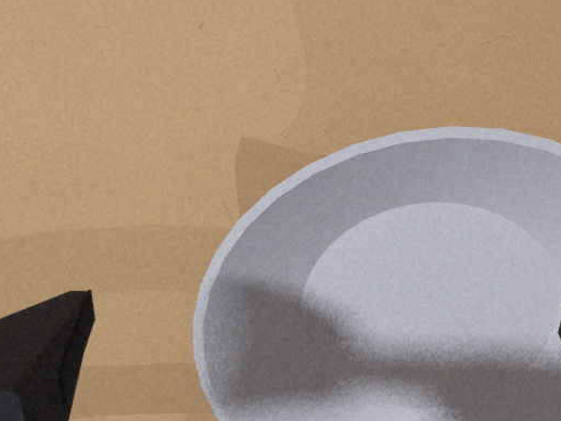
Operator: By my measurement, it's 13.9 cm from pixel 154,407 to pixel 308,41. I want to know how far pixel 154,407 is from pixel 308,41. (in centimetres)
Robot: 13.9
